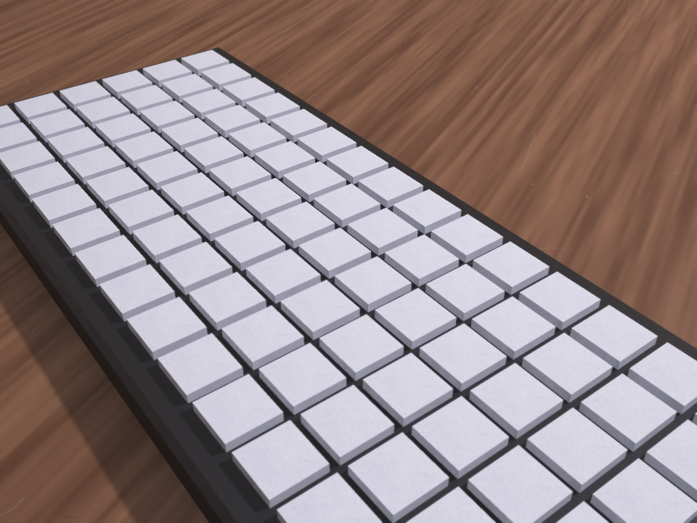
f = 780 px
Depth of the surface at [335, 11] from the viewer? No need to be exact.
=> ~45 centimeters.
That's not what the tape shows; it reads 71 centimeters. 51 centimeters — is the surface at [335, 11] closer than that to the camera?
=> No.
